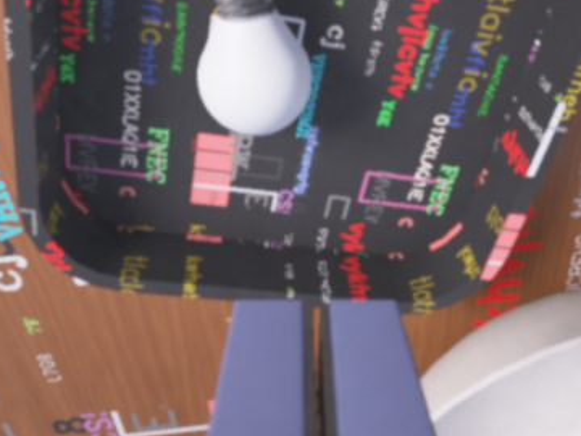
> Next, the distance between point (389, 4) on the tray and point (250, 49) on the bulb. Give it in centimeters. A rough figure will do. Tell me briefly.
Just about 4 cm.
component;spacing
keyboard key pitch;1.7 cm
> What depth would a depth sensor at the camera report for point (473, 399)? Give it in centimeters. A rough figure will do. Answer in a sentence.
Point (473, 399) sits about 27 cm away.
